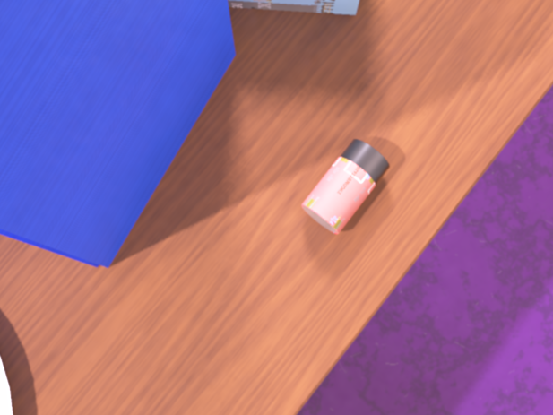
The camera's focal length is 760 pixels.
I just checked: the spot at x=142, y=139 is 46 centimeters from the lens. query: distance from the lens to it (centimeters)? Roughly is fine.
46
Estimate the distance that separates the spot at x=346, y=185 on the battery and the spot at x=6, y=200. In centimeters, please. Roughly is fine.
26
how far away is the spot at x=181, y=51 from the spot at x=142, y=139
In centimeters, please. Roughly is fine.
6
